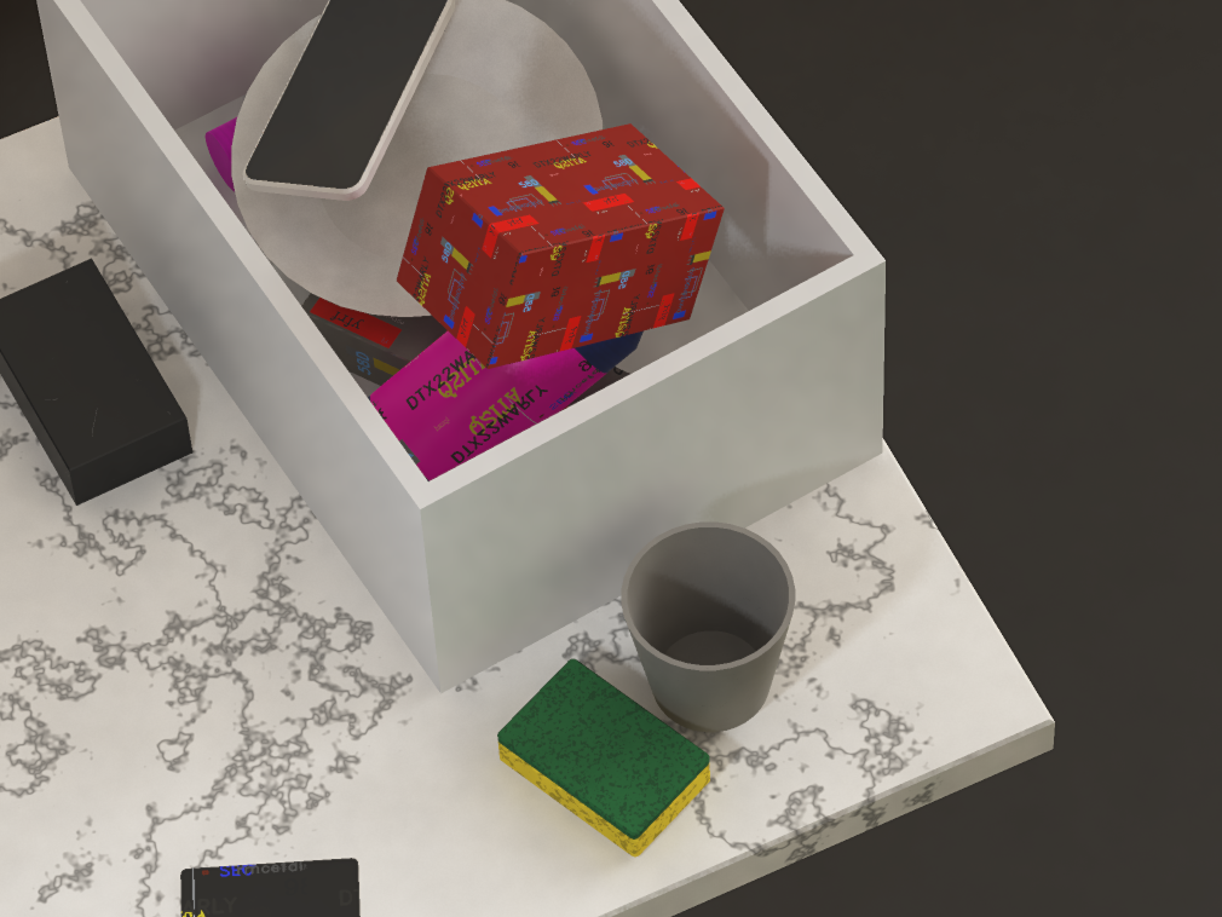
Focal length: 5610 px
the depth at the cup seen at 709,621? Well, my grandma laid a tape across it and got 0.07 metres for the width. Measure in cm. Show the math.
True size: about 7.0 cm (your figure)
Edges: (637, 653), (793, 594)
Size in pixels = sqrt((793 - 637)^2 + (653 - 594)^2) = 167 px
Distance from the camera = focal length * true size / size in pixels = 5610 * 7.0 / 167 = 235.1 cm
